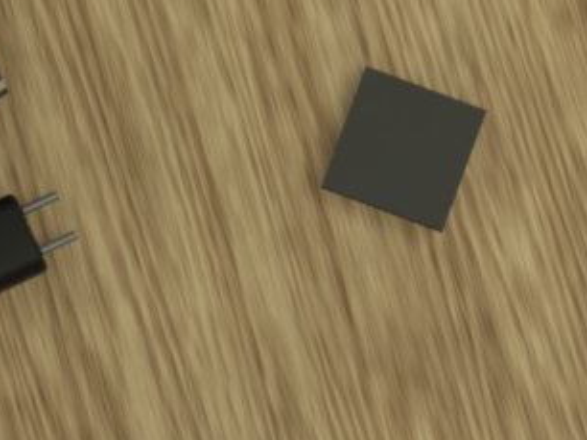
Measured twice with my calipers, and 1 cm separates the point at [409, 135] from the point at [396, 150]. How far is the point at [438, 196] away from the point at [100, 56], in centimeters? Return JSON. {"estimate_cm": 18}
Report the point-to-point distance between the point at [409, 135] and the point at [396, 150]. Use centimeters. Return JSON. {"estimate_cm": 1}
